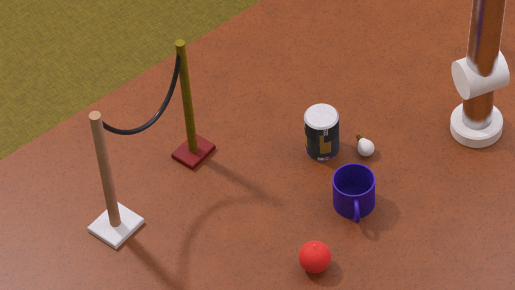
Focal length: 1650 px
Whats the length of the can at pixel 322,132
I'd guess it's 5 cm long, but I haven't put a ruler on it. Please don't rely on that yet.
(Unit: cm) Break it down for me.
Depth ~ 351.3 cm
Endpoints: (320, 103), (322, 160)
Span in pixels = sqrt((322 - 320)**2 + (160 - 103)**2) = 57 px
Physical span = depth * span in pixels / focal length = 351.3 * 57 / 1650 = 12.1 cm
